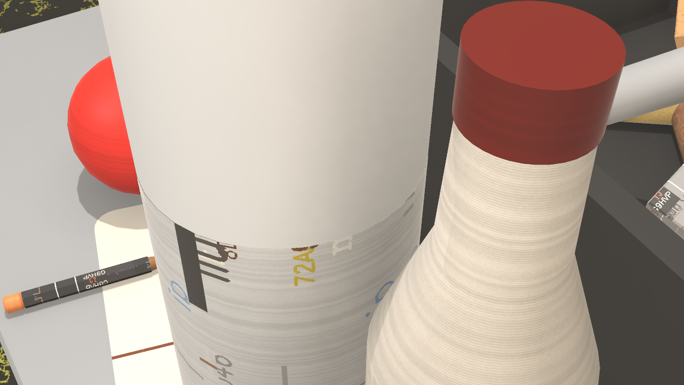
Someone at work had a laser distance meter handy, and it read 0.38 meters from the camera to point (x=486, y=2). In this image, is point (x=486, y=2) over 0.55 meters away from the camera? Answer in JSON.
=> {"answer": false}
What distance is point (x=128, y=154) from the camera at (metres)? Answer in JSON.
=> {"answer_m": 0.31}
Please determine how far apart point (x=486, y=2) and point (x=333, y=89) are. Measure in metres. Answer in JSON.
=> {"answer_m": 0.26}
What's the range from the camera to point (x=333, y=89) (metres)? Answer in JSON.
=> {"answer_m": 0.14}
